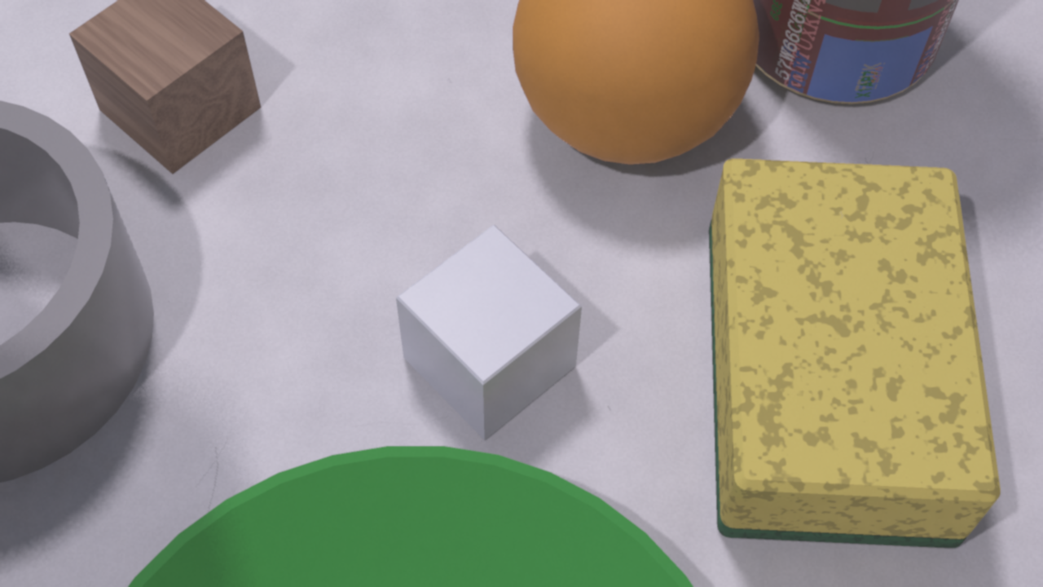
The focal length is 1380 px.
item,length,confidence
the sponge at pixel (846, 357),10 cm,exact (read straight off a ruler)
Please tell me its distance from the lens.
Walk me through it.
Actual size ≈ 10.0 cm (as stated)
Opposite edges: (848, 163), (859, 543)
Size in the image = √((859 - 848)² + (543 - 163)²) = 380 px
Distance from the camera = focal length × actual size / size in the image = 1380 × 10.0 / 380 = 36.3 cm
